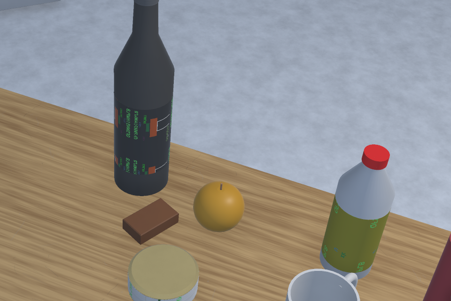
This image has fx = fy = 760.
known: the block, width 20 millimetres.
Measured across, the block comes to 20 millimetres.
